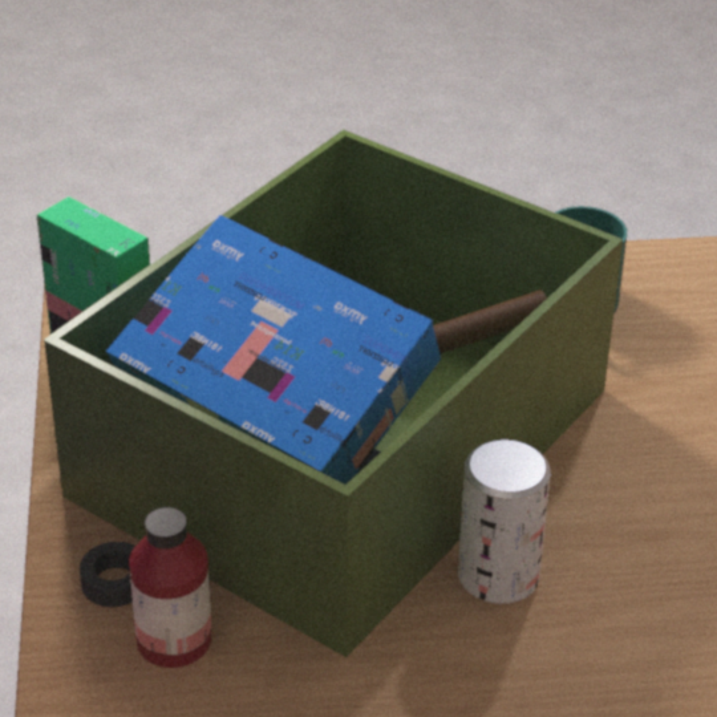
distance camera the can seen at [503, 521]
~1.37 meters
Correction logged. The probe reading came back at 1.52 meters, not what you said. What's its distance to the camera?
1.52 meters
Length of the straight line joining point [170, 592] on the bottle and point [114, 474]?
~0.18 meters
